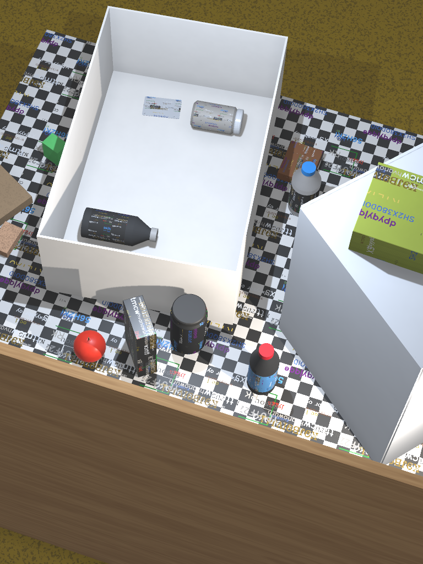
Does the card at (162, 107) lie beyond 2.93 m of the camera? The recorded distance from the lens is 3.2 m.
Yes.
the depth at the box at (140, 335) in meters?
Approximately 2.66 m.
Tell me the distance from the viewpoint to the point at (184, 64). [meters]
Approximately 3.17 m.
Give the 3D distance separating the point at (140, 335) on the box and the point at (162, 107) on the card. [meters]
Approximately 0.79 m.
